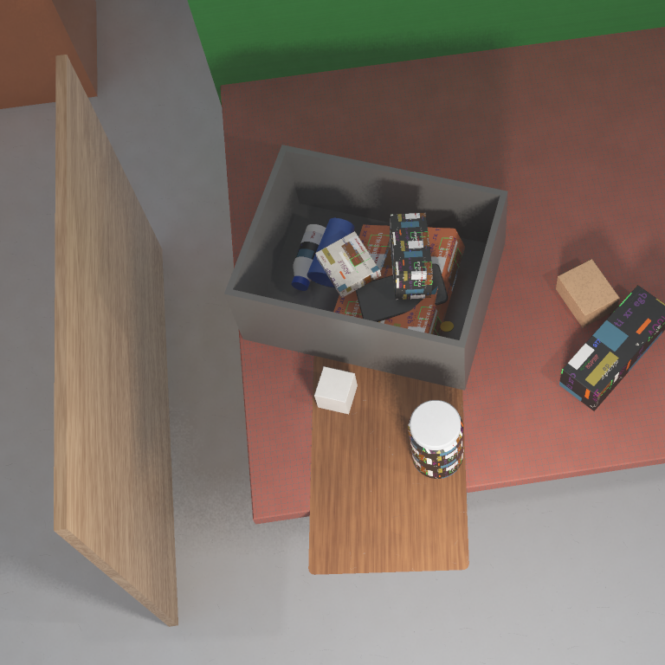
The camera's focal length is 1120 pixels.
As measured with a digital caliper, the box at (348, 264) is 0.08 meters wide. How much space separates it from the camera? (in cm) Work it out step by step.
Actual size = 8.0 cm (given)
Endpoints: (328, 276), (368, 252)
Size in the image = sqrt((368 - 328)^2 + (276 - 252)^2) = 47 px
Distance = focal length * actual size / size in the image = 1120 * 8.0 / 47 = 190.6 cm
